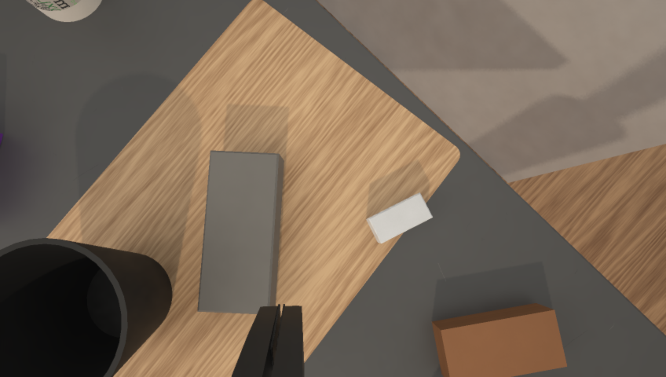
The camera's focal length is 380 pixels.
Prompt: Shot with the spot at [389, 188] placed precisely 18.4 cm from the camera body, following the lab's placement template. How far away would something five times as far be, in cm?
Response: That would be 92 cm.

